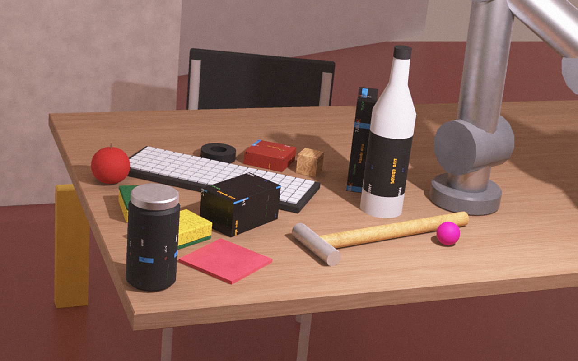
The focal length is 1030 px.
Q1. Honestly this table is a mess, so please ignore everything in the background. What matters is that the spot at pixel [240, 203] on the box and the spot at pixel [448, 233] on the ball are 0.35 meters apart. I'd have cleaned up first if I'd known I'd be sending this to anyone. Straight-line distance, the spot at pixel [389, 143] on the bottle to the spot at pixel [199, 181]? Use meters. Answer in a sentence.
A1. The distance from the spot at pixel [389, 143] on the bottle to the spot at pixel [199, 181] is 0.35 meters.

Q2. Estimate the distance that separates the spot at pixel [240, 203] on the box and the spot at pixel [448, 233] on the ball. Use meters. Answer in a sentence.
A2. The straight-line distance between the spot at pixel [240, 203] on the box and the spot at pixel [448, 233] on the ball is 0.35 meters.

